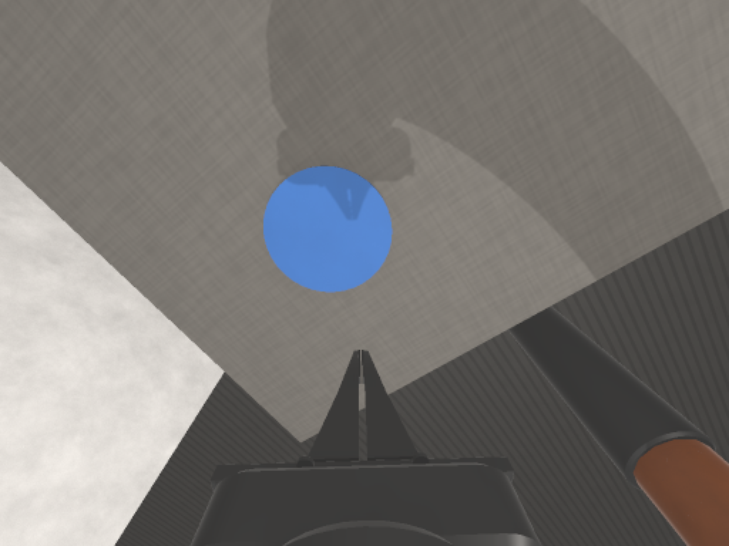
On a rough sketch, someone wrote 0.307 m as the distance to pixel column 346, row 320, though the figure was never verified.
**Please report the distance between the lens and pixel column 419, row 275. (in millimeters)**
270 millimeters

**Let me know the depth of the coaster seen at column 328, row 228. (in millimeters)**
251 millimeters

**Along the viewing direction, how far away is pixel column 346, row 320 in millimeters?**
286 millimeters

